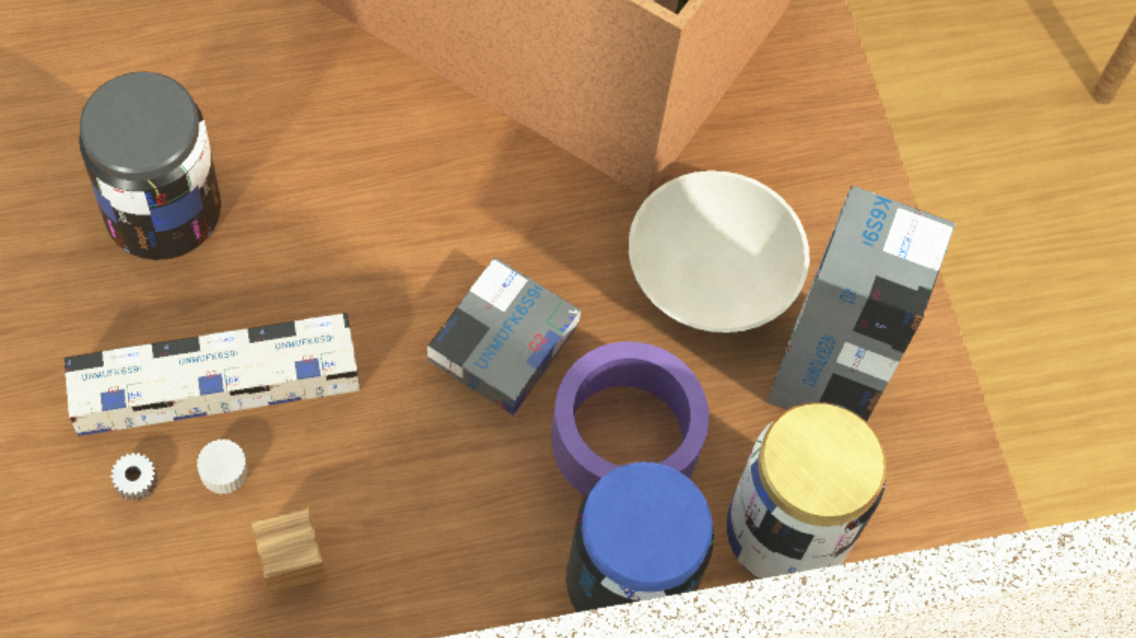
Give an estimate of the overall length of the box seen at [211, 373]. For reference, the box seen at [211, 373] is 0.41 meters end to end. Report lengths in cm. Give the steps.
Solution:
Actual size = 41.0 cm (your figure)
So the length is 41.0 cm.
